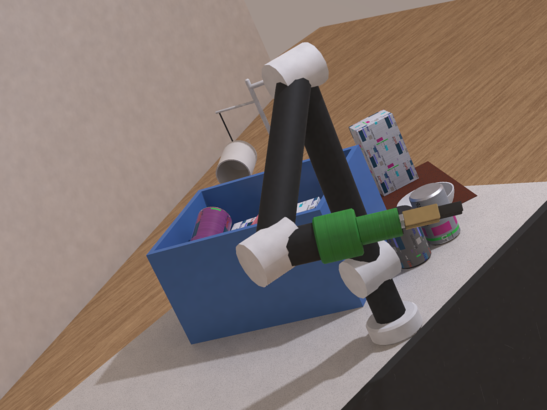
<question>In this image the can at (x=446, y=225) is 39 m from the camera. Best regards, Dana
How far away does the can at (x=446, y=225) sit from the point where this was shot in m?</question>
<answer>I think there's been a mix-up: it looks like 2.5 m, not 39 m.</answer>
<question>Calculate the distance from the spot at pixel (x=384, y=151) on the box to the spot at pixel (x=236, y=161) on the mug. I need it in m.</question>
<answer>About 0.4 m, straight-line.</answer>
